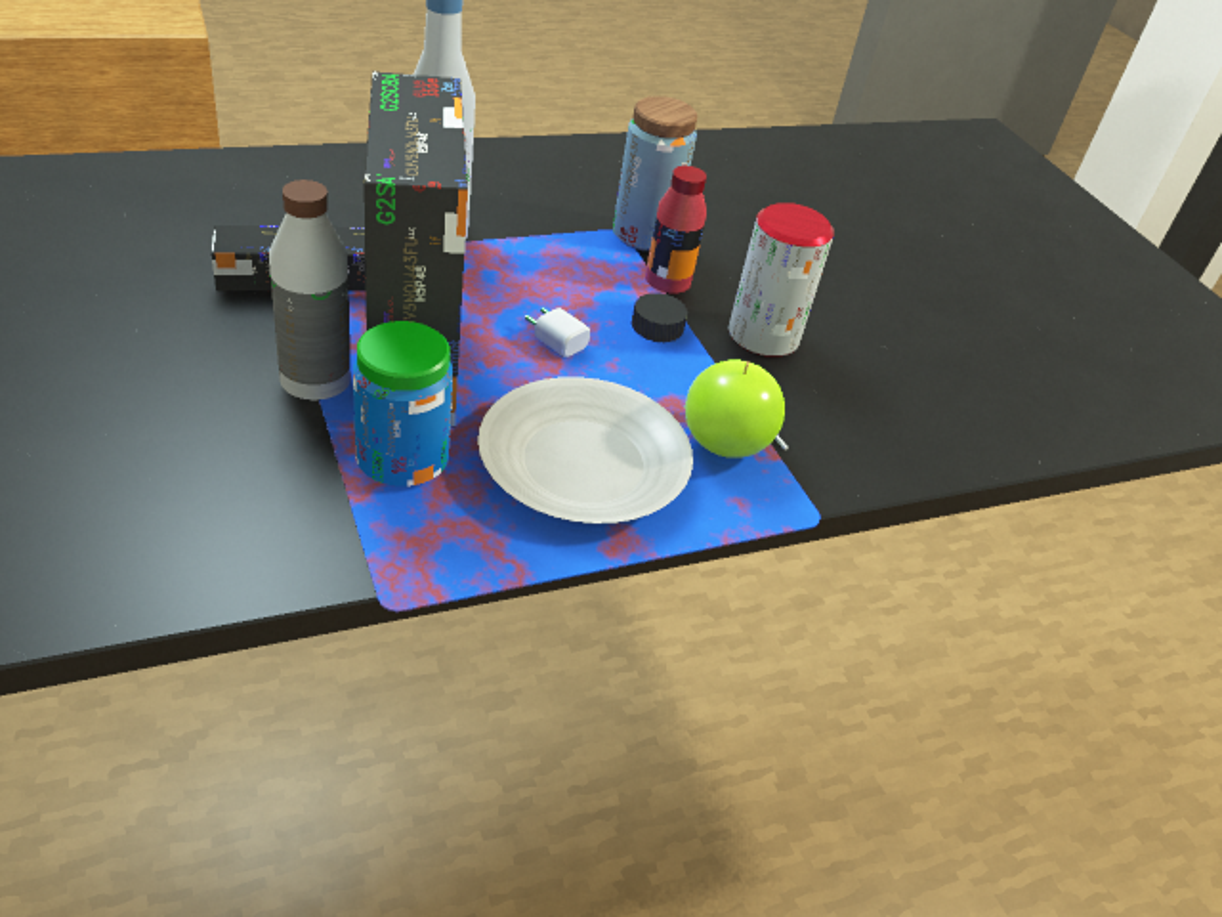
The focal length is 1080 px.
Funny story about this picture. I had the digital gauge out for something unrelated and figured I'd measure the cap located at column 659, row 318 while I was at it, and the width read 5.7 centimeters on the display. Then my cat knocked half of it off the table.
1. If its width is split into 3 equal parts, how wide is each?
1.9 centimeters
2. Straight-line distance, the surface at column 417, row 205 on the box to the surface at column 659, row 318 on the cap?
36.2 centimeters
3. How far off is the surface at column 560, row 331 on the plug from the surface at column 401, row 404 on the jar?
26.6 centimeters
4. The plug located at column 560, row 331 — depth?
109.4 centimeters
